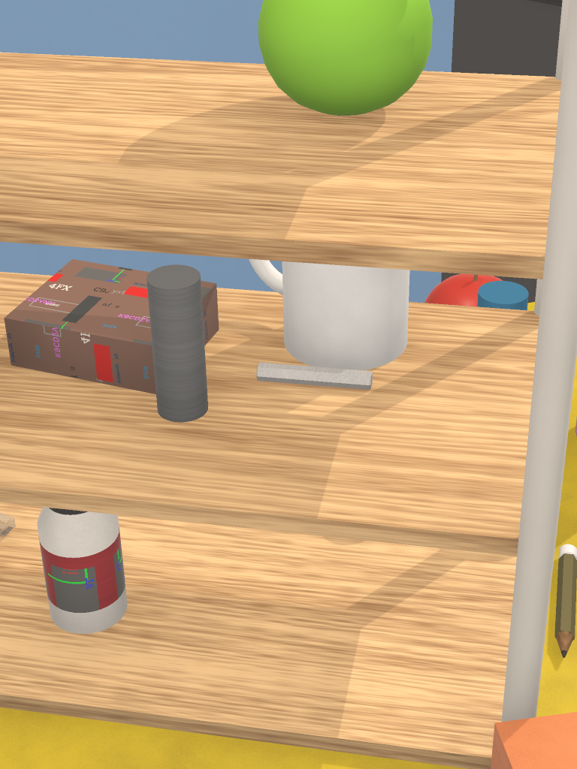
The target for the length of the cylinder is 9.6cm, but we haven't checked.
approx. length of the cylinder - 7.7cm
